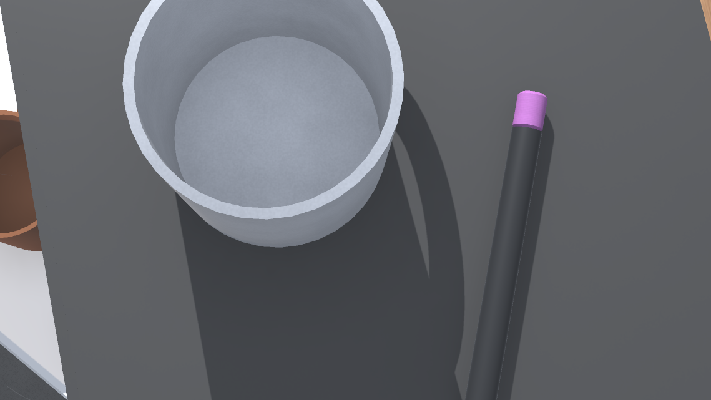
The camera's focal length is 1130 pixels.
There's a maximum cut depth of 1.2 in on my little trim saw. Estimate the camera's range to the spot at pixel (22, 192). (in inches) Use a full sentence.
Measured from the camera, the spot at pixel (22, 192) is 34.2 in away.
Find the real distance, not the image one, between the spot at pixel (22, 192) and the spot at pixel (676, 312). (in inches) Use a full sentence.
In the real scene, the spot at pixel (22, 192) and the spot at pixel (676, 312) are separated by 24 in, point to point.
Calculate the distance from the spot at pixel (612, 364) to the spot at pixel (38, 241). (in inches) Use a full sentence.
In the real scene, the spot at pixel (612, 364) and the spot at pixel (38, 241) are separated by 21.2 in, point to point.
